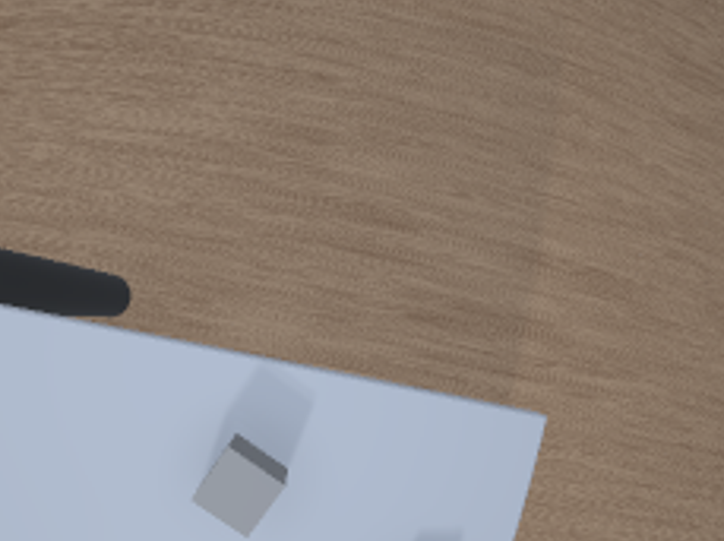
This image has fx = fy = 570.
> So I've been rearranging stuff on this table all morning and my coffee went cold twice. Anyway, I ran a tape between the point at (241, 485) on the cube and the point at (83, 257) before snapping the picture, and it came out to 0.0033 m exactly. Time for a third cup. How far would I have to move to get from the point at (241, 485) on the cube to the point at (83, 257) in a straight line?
0.0033 m can't be right. It looks like about 0.895 m.
